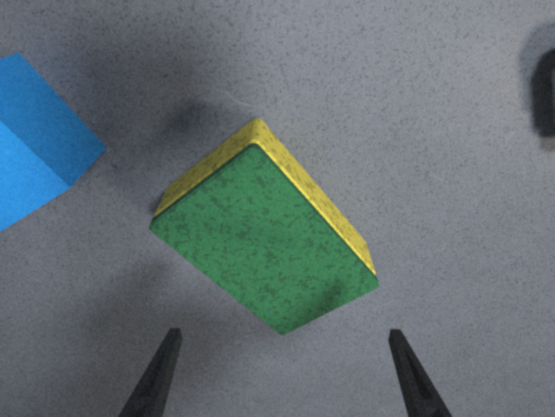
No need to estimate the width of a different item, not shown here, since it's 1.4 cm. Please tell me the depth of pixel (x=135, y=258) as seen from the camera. Roughly 19.6 cm.
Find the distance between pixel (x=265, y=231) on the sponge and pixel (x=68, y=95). Roughly 9.6 cm.
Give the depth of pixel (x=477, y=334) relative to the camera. Roughly 23.1 cm.
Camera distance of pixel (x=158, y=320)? Roughly 22.4 cm.
